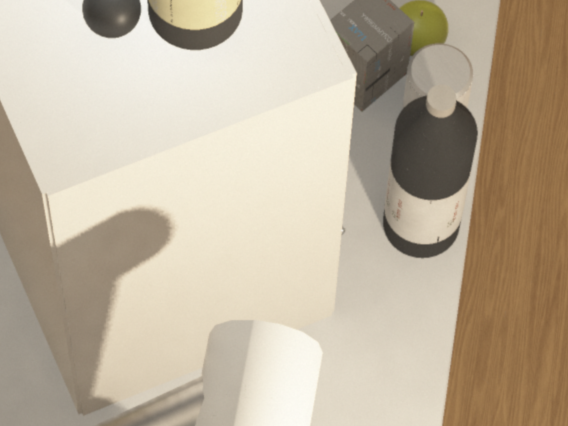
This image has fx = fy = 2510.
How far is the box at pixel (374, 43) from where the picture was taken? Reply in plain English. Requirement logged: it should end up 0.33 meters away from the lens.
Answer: The camera is separated from the box at pixel (374, 43) by 2.82 meters.
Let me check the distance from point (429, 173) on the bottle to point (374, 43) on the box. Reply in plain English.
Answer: Point (429, 173) on the bottle and point (374, 43) on the box are 0.23 meters apart.
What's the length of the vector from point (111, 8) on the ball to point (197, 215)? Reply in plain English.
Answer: Between point (111, 8) on the ball and point (197, 215), the distance is 0.25 meters.
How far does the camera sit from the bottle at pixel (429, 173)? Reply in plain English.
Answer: The bottle at pixel (429, 173) sits 2.64 meters from the camera.
